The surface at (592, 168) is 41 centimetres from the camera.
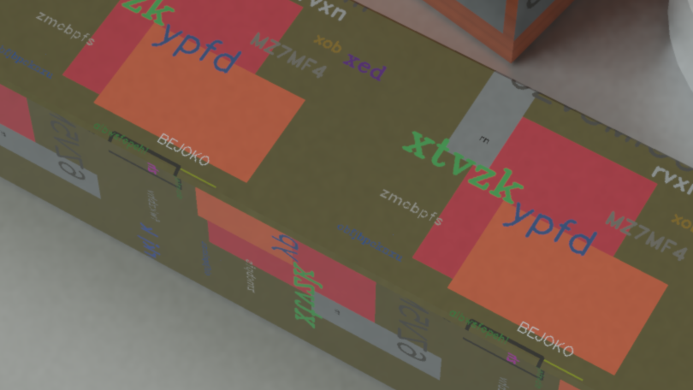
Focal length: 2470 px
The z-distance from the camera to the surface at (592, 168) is 41 centimetres.
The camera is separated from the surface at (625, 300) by 39.8 centimetres.
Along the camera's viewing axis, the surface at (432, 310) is 39.8 centimetres out.
